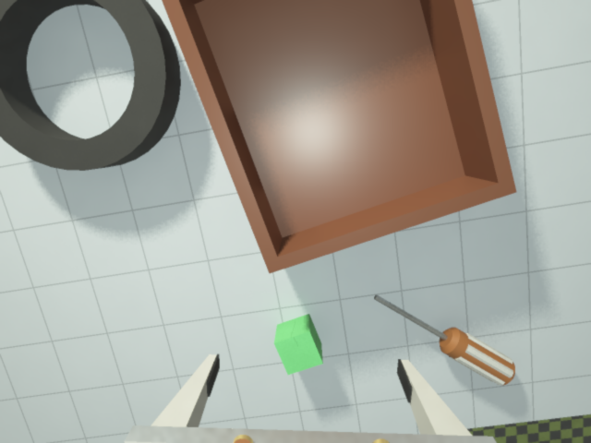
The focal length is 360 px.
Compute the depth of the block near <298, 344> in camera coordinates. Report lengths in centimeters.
22.6
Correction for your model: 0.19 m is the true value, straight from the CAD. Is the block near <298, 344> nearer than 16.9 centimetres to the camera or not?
no
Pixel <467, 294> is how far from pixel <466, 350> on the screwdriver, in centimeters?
3
